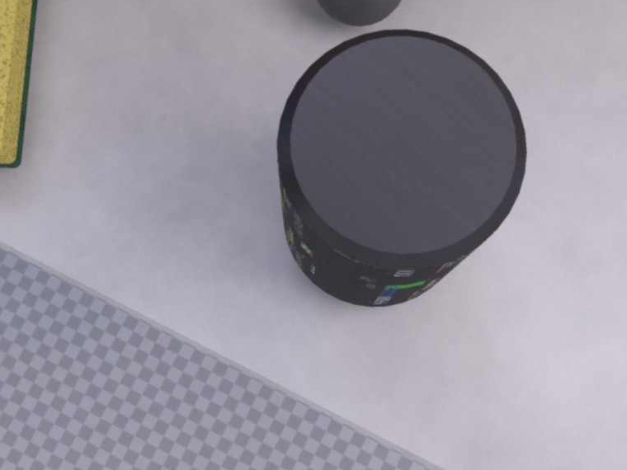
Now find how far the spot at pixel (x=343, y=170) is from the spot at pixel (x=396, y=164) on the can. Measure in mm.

15

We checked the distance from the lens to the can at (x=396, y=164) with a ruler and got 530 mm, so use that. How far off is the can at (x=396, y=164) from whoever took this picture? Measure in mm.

530

